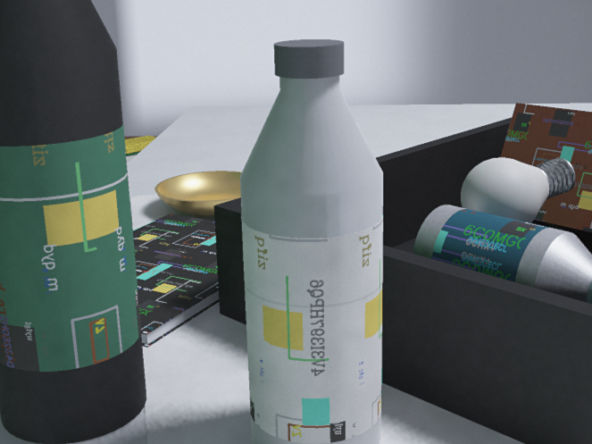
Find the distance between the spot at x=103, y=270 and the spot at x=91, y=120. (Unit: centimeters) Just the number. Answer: 7
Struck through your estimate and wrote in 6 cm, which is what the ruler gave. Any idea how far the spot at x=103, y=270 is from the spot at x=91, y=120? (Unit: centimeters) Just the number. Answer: 6
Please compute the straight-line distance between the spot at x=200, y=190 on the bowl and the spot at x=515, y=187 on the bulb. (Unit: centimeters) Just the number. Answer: 29
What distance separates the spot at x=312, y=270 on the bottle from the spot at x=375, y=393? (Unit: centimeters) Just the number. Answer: 6
